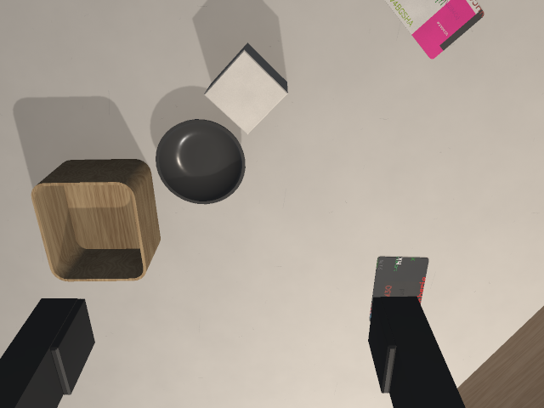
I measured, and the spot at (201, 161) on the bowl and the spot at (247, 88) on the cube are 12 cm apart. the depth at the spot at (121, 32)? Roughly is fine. about 47 cm
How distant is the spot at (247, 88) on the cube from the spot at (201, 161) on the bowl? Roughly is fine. 12 cm
